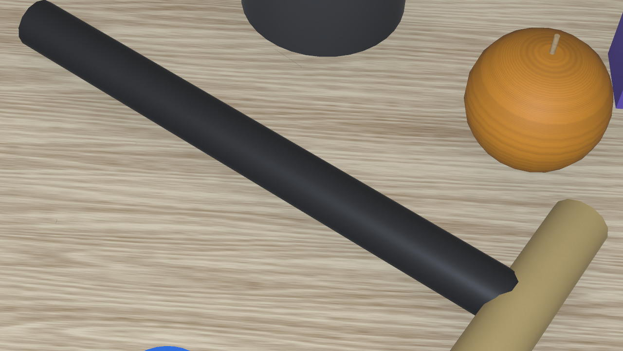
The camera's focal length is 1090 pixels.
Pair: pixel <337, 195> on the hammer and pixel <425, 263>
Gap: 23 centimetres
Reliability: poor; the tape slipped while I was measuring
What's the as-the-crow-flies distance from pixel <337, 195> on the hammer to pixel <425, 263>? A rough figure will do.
approximately 5 centimetres
